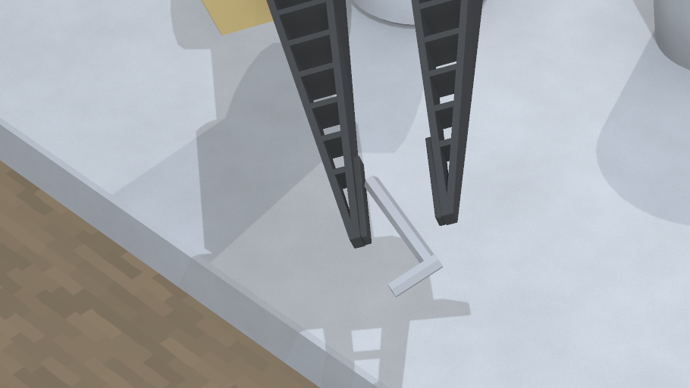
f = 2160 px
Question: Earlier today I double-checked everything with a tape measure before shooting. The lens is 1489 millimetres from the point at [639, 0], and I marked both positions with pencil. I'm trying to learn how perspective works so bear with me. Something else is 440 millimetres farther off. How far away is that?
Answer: 1929 millimetres.

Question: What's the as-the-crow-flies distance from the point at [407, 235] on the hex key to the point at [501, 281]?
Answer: Approximately 414 millimetres.

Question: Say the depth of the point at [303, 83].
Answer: Approximately 943 millimetres.

